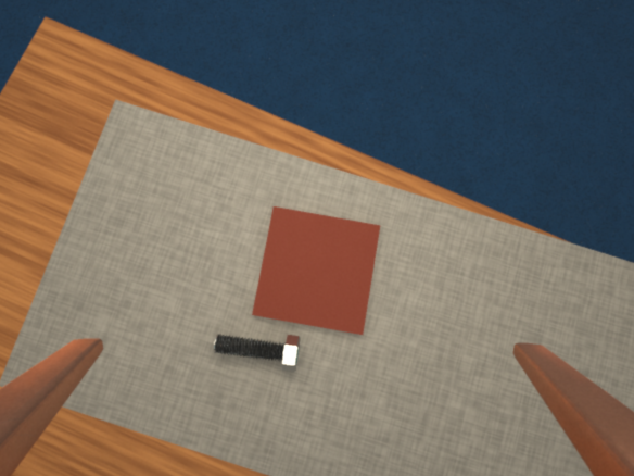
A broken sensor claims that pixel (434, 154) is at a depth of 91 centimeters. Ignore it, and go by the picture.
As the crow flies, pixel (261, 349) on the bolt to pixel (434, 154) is 82 centimeters.
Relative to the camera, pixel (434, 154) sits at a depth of 106 centimeters.
